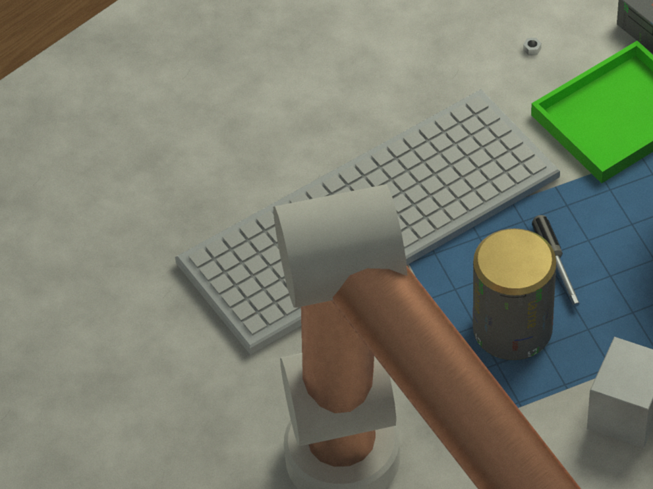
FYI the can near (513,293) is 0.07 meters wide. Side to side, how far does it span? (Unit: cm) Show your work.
Real size ≈ 7.0 cm (given)
No estimate is needed, so the answer is 7.0 cm.
